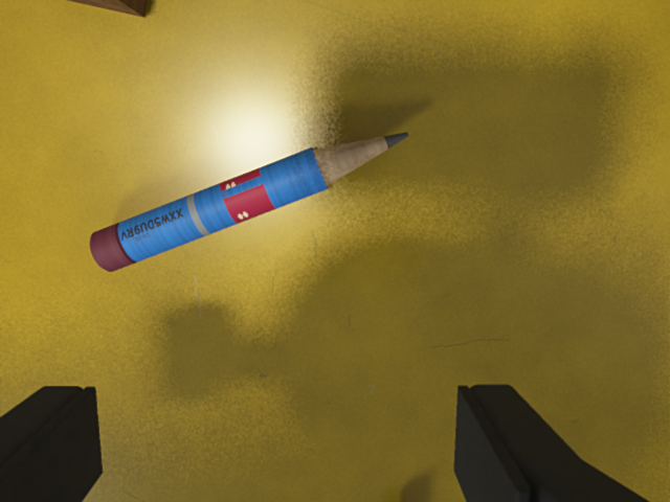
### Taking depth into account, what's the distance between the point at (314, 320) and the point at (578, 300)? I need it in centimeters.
9.1

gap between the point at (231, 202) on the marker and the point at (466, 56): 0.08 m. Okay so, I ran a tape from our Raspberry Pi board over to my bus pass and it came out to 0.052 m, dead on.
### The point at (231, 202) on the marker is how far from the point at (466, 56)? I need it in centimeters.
8

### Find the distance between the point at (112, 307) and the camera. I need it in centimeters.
16.8

